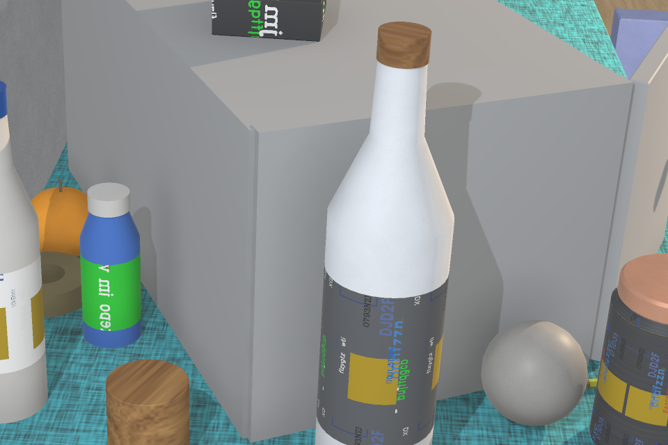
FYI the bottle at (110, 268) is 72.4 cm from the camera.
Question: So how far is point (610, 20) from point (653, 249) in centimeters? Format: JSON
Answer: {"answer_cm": 262.1}

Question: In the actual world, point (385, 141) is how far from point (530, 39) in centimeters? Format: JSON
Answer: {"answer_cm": 18.2}

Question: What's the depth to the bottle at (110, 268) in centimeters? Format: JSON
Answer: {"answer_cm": 72.4}

